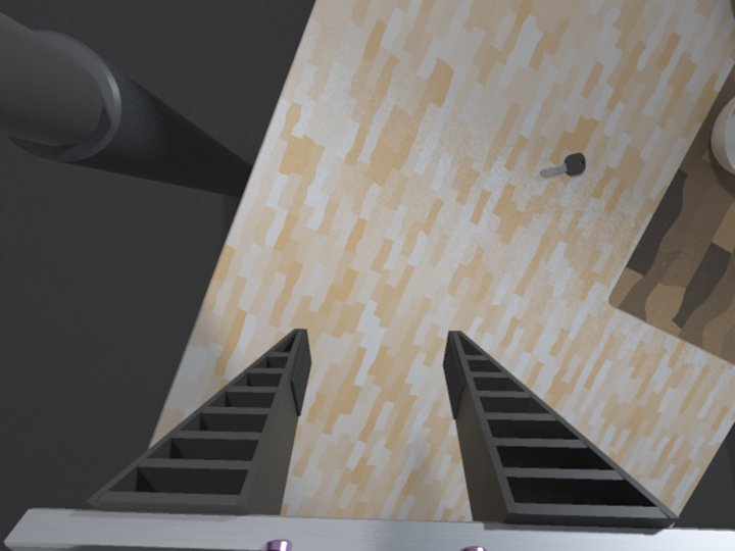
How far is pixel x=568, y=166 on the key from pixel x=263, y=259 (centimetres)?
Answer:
30.7
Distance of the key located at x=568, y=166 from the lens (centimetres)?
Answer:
33.1
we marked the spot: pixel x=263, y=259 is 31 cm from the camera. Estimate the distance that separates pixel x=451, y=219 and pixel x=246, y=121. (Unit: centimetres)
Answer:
73.4
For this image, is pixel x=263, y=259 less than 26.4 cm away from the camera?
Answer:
No
